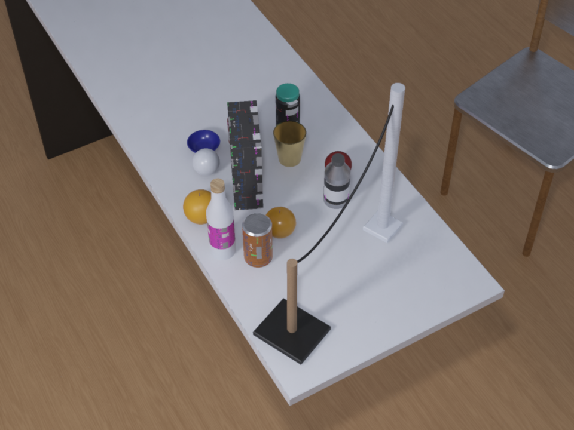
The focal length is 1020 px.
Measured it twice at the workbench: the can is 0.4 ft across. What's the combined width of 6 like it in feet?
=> 2.4
